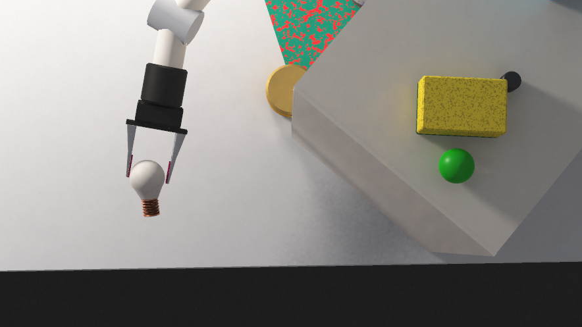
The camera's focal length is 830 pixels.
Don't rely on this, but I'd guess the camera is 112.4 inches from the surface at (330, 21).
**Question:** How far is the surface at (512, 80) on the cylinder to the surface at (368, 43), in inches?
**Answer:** 6.7

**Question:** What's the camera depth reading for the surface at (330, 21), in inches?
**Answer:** 55.2

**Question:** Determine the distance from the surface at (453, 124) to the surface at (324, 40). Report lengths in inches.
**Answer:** 20.8

